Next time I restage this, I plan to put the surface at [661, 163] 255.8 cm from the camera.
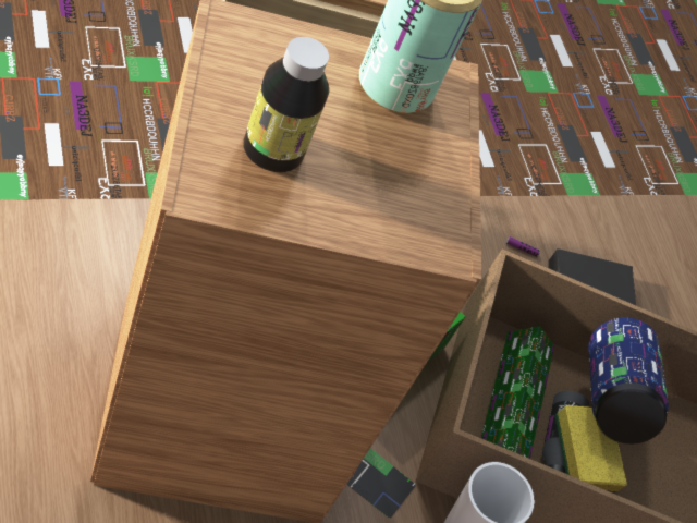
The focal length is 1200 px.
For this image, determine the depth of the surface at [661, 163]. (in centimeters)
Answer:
290.6
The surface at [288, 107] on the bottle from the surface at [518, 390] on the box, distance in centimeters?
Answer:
62.2
